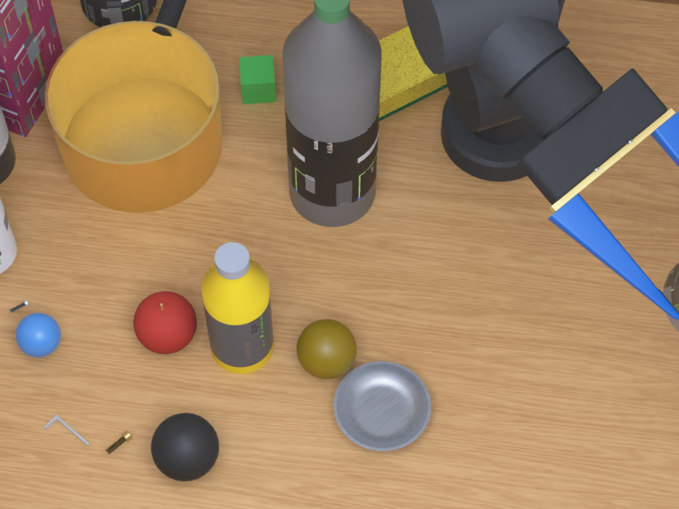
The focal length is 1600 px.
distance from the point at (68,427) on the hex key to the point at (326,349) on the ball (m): 0.25
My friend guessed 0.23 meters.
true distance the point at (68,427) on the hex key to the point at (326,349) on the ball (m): 0.25
